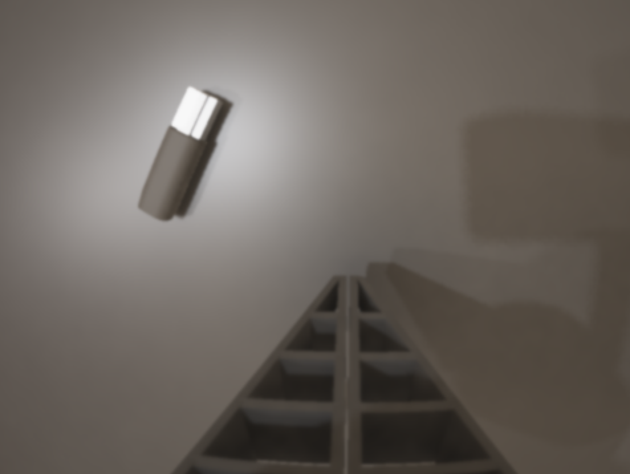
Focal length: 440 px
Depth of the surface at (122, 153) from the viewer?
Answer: I'd say 15.7 centimetres.
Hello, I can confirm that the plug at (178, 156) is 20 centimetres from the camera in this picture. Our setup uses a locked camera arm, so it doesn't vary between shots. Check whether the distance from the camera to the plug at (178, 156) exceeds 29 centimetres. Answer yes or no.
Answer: No.
